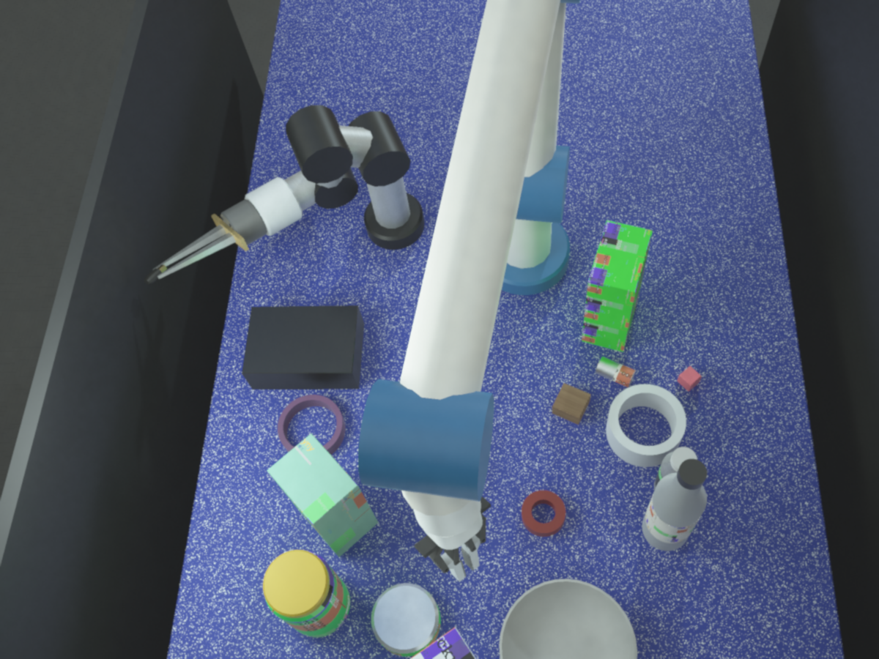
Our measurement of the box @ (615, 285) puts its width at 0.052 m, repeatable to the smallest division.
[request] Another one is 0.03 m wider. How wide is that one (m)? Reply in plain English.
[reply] It works out to 0.082 m.
